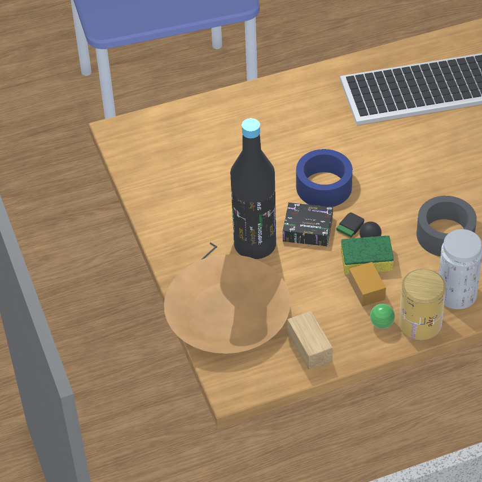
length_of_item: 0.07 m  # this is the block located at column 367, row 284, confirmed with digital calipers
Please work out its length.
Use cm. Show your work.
Physical size = 7.0 cm (given)
So the length is 7.0 cm.
